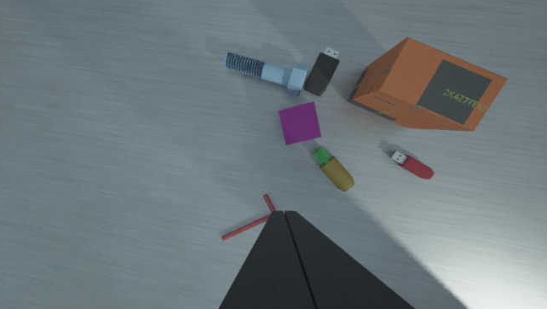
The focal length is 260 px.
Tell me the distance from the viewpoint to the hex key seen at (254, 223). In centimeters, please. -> 28 cm
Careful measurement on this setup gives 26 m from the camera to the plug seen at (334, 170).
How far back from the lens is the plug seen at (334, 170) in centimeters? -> Roughly 26 cm. The 26 m figure must have the wrong number or unit.
